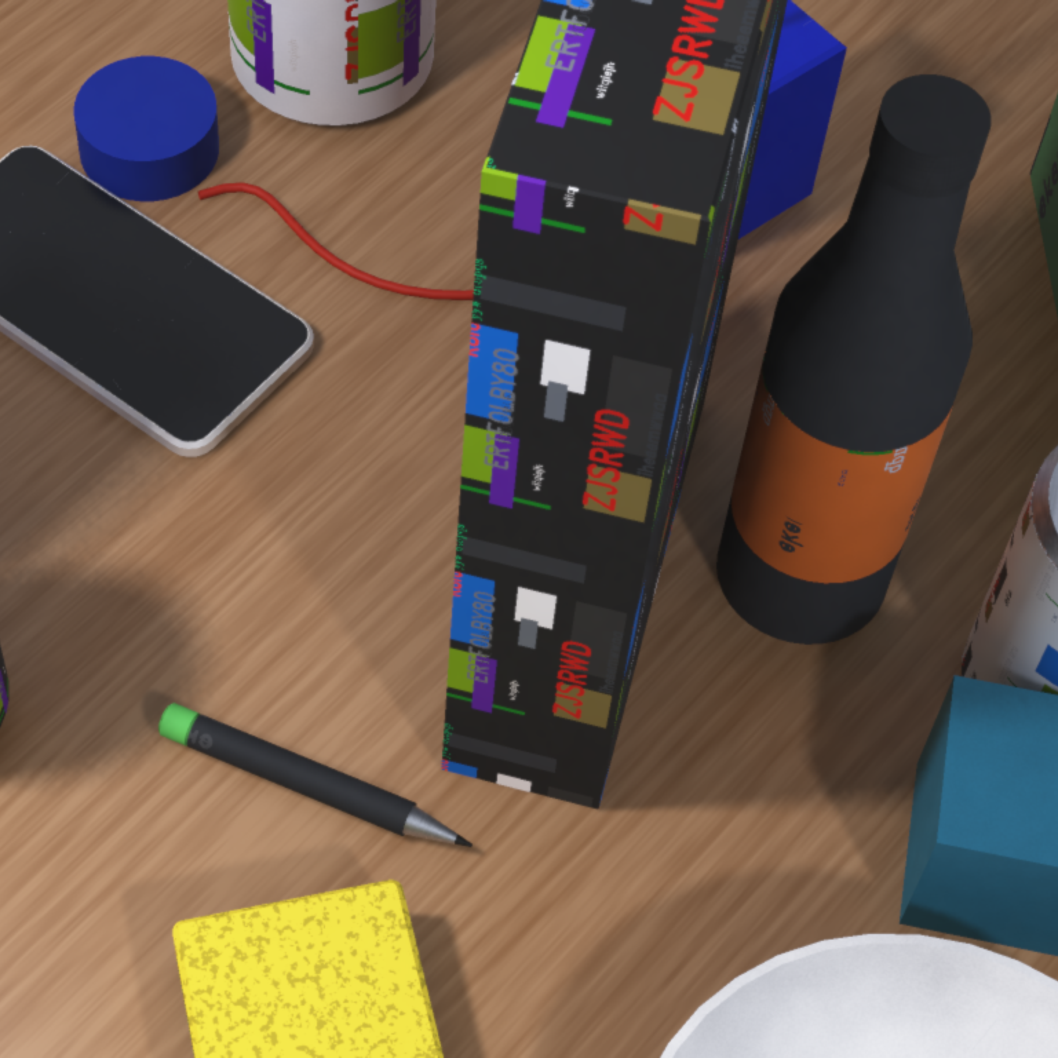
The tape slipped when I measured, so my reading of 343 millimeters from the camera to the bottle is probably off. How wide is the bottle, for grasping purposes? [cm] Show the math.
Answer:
Distance: about 72.0 cm
Opposite edges: (771, 326), (956, 390)
Size in the image = sqrt((956 - 771)^2 + (390 - 326)^2) = 196 px
Focal length: about 2400 px
Actual size = distance * size in the image / focal length = 72.0 * 196 / 2400 = 5.9 cm
